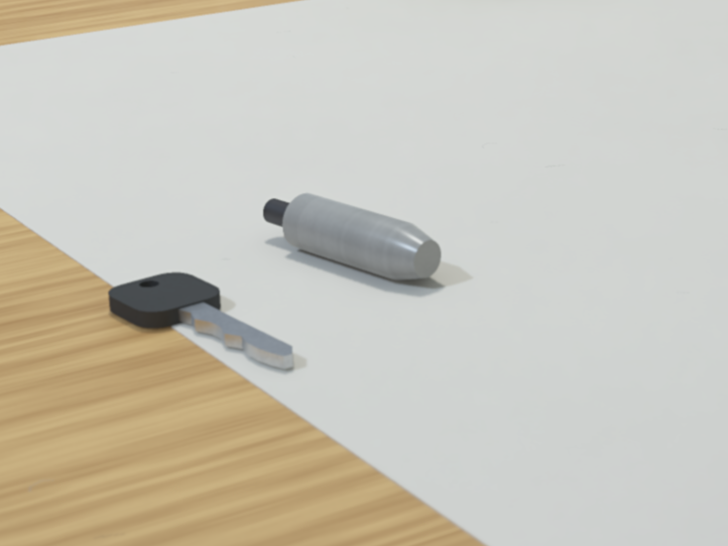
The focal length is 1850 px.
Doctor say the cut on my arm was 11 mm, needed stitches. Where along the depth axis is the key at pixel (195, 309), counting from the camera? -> 352 mm
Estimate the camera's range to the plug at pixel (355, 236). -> 372 mm
